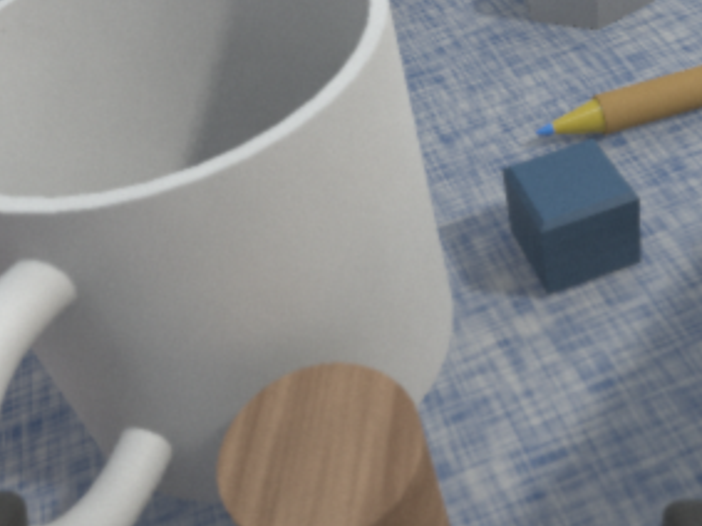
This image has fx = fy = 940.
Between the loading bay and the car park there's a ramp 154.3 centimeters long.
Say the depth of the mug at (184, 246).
14.1 centimeters or so.

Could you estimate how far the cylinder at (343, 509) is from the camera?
About 13.7 centimeters from the camera.

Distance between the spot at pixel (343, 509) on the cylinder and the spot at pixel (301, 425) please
Somewhere around 1.7 centimeters.

